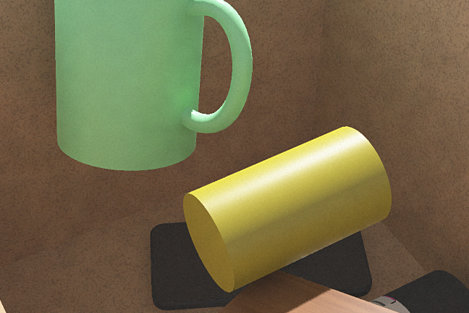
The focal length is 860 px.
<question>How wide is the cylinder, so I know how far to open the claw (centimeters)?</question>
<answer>4.6 cm</answer>
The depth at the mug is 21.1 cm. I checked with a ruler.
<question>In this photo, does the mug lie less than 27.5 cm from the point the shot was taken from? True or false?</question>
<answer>True</answer>
